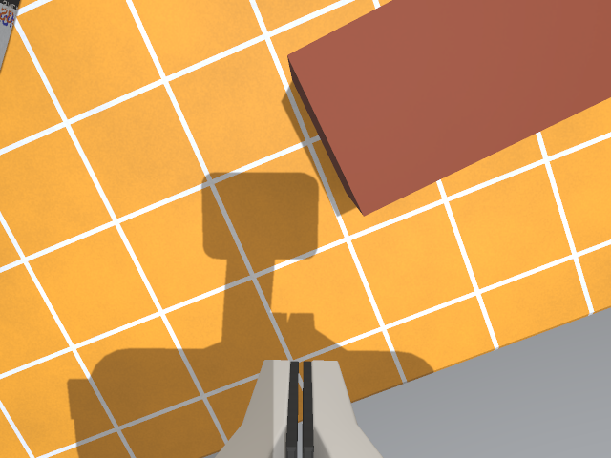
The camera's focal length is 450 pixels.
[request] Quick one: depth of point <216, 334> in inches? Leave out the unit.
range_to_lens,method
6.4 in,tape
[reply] 6.4
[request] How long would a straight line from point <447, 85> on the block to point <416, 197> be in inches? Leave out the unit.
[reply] 2.2
